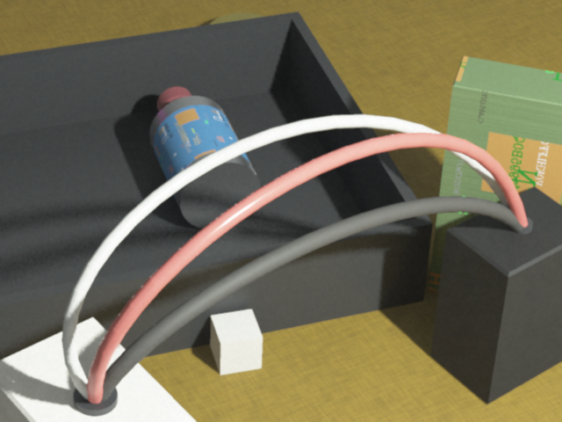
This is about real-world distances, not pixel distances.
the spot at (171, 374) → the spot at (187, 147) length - 19.7 cm
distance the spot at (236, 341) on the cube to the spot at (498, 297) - 18.8 cm
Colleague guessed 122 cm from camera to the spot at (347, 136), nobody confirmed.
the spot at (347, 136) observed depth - 130.9 cm
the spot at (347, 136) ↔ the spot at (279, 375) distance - 23.4 cm
